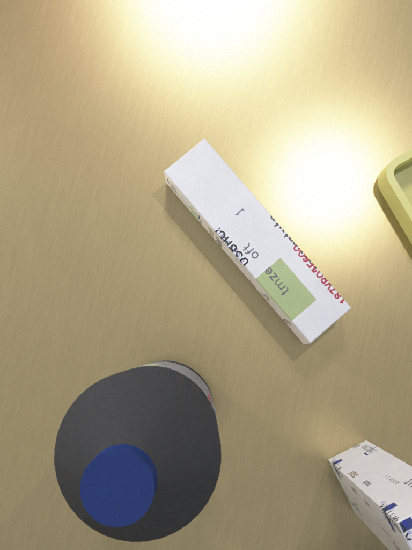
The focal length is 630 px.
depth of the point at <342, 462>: 53 centimetres
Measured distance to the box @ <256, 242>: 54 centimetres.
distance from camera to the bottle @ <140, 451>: 26 centimetres
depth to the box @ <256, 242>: 54 centimetres
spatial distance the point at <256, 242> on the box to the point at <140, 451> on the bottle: 30 centimetres
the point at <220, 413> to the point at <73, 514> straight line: 16 centimetres
